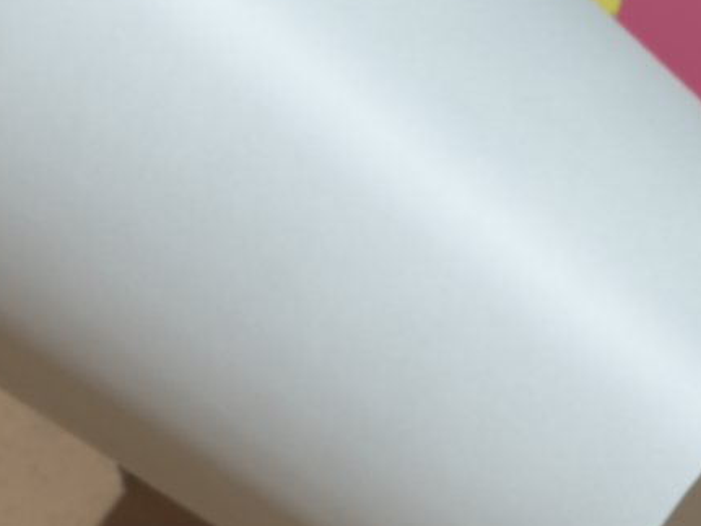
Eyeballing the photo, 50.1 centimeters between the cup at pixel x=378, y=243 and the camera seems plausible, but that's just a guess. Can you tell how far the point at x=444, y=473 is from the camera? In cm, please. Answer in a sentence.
The point at x=444, y=473 sits about 42.3 centimeters away.
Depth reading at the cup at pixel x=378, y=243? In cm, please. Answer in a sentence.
The cup at pixel x=378, y=243 sits about 42.6 centimeters away.
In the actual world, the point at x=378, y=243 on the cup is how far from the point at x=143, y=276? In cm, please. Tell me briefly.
Approximately 2.6 centimeters.
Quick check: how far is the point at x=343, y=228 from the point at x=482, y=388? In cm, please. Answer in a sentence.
It comes to 2.1 centimeters.
